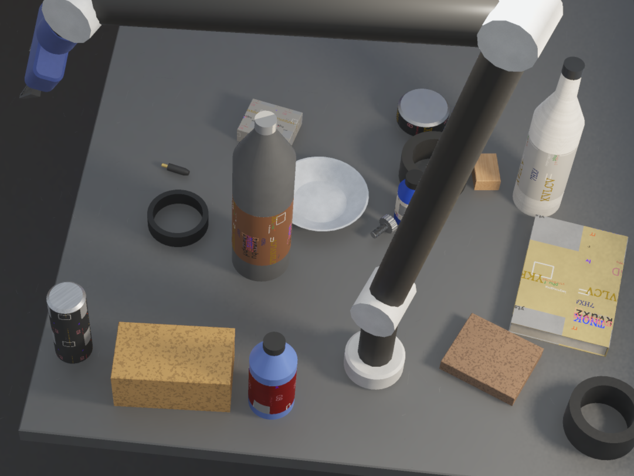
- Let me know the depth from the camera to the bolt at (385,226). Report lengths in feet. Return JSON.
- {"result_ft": 7}
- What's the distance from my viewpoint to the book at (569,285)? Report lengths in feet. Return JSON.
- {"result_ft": 6.8}
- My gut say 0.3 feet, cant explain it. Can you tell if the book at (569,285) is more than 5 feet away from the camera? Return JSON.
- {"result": true}
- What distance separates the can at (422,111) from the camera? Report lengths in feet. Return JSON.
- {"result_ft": 7.4}
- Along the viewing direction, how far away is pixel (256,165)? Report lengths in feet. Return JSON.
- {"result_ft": 6.2}
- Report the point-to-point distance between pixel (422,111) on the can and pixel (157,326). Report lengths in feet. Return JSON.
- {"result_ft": 2}
